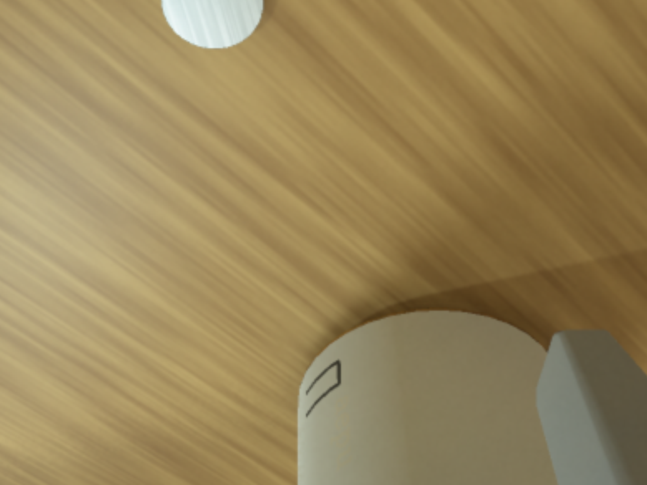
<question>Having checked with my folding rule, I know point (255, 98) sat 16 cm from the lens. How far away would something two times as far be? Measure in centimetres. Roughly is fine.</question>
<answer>32</answer>
